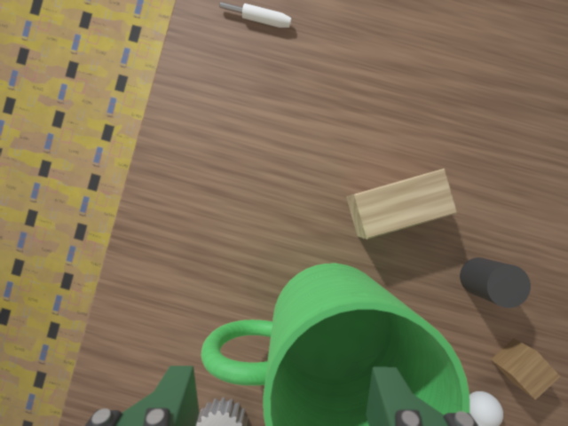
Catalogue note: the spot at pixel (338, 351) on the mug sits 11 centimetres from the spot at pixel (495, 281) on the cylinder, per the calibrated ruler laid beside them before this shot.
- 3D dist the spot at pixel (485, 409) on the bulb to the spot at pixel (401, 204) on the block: 14 centimetres
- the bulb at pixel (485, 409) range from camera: 22 centimetres
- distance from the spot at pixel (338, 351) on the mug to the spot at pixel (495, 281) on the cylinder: 11 centimetres
